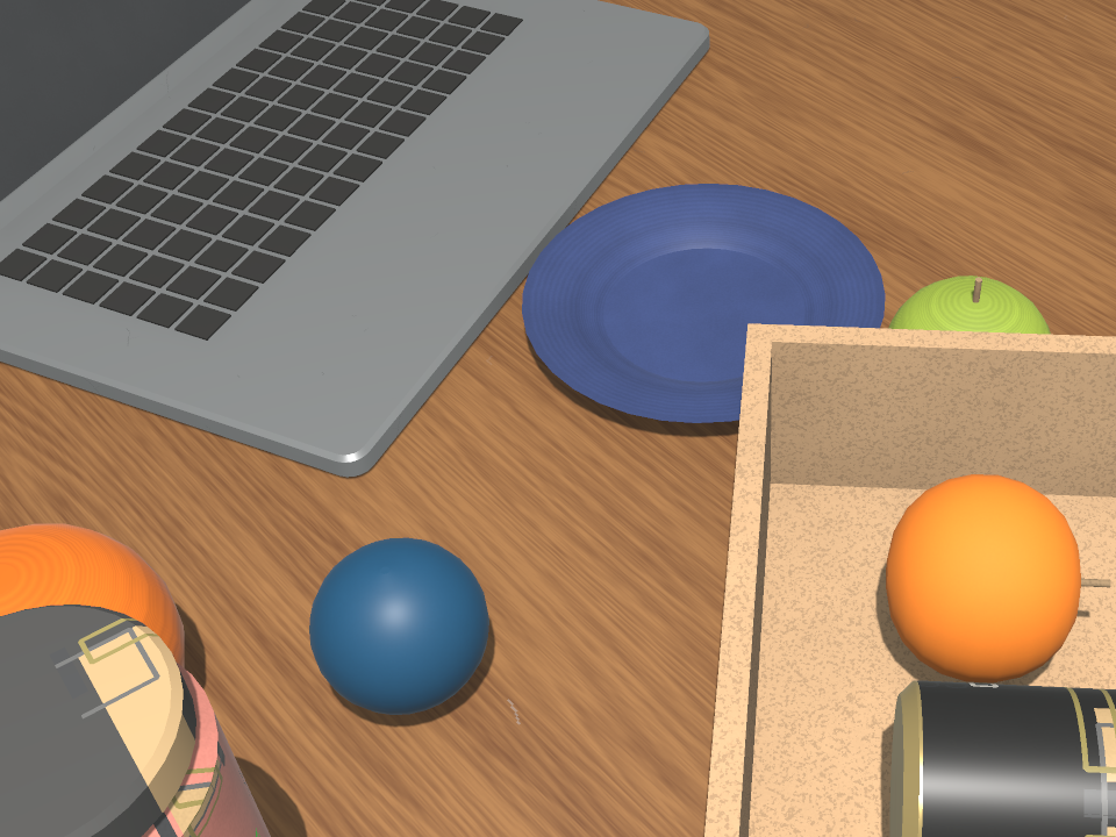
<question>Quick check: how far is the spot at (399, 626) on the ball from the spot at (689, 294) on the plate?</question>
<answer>9 inches</answer>
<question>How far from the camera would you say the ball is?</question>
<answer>18.2 inches</answer>
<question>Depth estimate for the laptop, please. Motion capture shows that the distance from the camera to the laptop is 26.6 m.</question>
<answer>I think there's been a mix-up: it looks like 26.6 inches, not 26.6 m.</answer>
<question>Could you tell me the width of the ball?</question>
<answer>2.2 inches</answer>
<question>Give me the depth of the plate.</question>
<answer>25.2 inches</answer>
